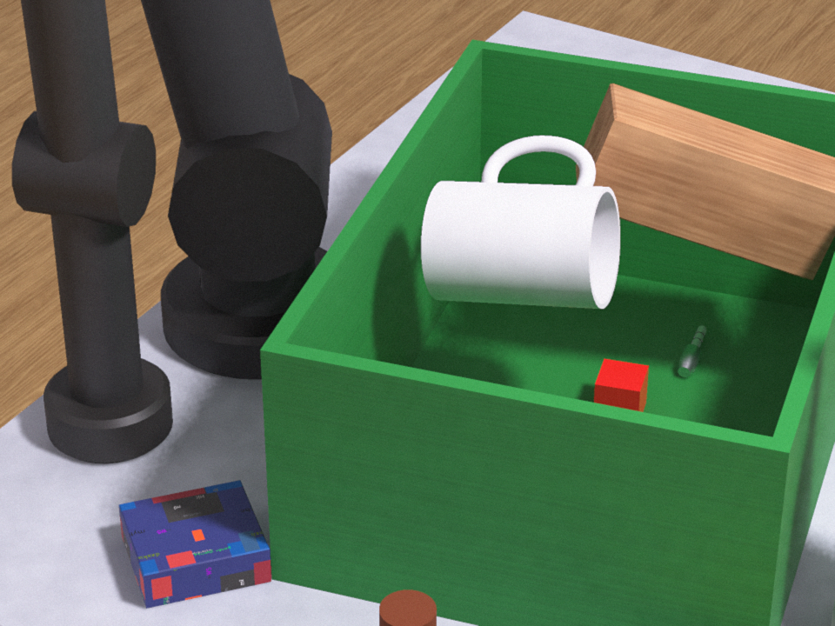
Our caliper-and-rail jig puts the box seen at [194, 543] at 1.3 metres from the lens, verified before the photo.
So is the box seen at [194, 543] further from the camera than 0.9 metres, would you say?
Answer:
Yes
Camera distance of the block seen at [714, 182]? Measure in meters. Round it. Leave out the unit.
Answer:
1.3
